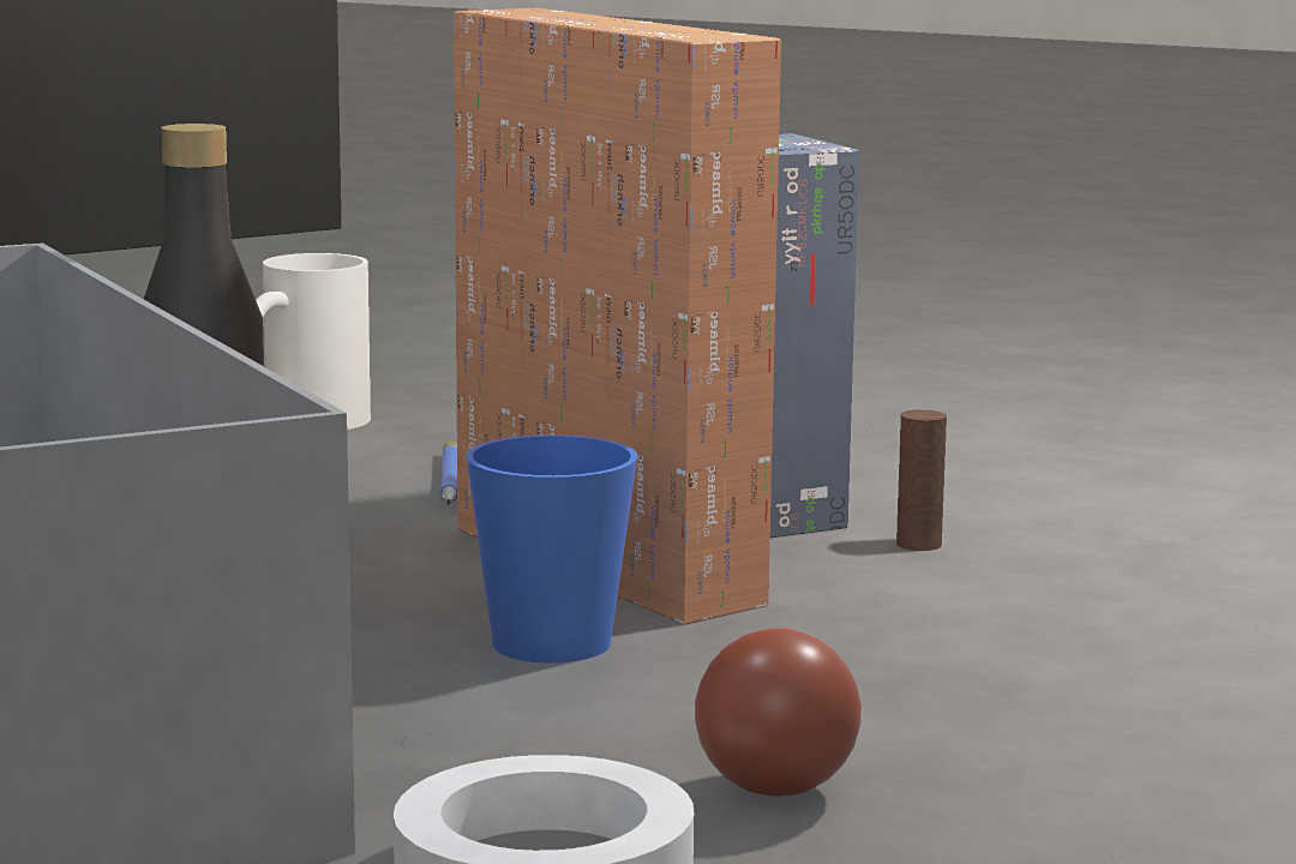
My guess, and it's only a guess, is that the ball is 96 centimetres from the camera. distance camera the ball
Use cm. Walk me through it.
Physical size ≈ 6.5 cm
Edges: (719, 771), (837, 653)
Size in pixels = √((837 - 719)² + (771 - 653)²) = 167 px
Focal length ≈ 2510 px
Depth = focal length · physical size / size in pixels = 2510 · 6.5 / 167 = 97.7 cm
